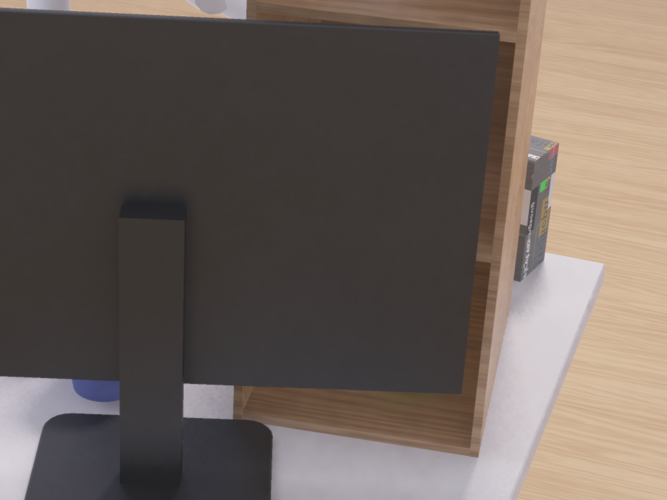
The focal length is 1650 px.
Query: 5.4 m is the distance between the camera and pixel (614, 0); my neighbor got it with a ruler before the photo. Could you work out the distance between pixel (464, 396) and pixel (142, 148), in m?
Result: Straight line: 0.52 m.
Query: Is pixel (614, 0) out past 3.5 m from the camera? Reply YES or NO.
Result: YES.
